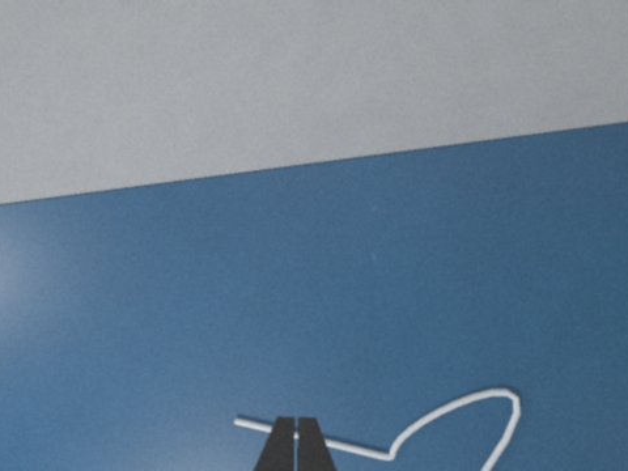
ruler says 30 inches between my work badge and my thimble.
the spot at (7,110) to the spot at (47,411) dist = 42.2 inches
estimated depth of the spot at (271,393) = 10.6 inches
